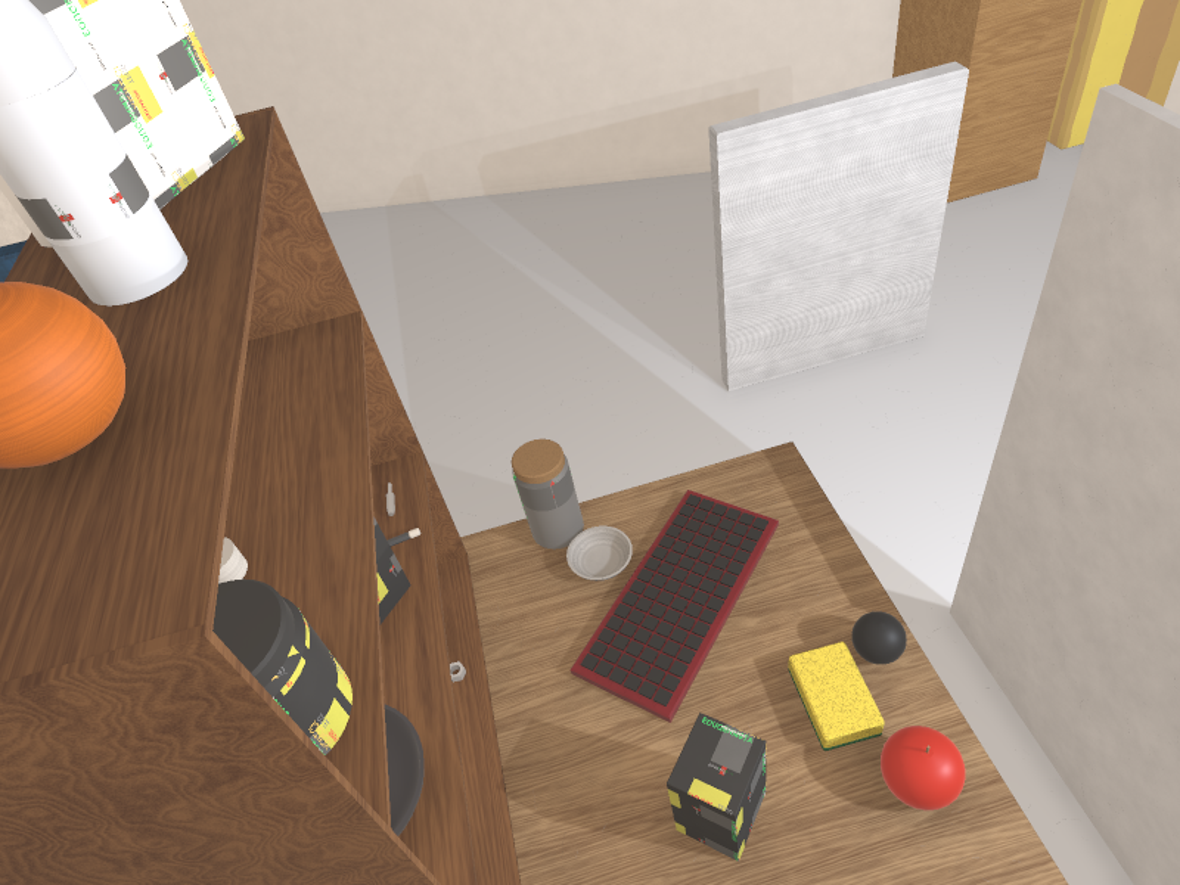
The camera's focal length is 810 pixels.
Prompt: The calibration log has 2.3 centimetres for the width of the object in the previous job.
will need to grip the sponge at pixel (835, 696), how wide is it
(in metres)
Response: 0.068

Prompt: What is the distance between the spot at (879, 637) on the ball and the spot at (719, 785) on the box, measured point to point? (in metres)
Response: 0.26

